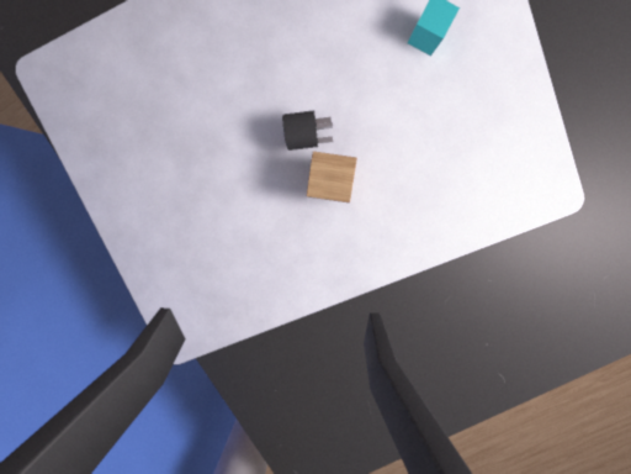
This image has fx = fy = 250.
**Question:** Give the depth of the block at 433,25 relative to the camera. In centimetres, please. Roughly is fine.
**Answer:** About 26 centimetres

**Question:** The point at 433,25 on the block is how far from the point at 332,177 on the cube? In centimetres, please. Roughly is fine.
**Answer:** About 19 centimetres

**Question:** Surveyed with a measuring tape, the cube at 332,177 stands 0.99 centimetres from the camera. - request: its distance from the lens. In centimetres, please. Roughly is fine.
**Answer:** Roughly 27 centimetres. The 0.99 centimetres figure must have the wrong number or unit.

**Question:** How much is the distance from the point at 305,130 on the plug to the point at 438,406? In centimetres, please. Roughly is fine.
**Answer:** About 41 centimetres

